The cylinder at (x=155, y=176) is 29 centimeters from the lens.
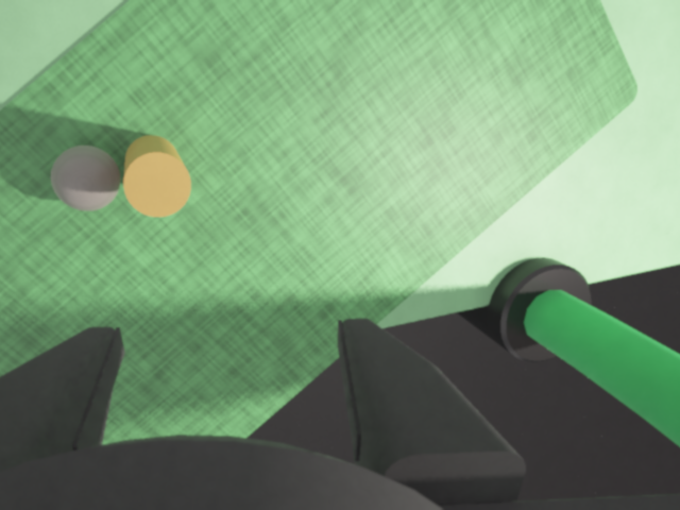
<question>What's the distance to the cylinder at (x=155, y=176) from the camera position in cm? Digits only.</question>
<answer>29</answer>
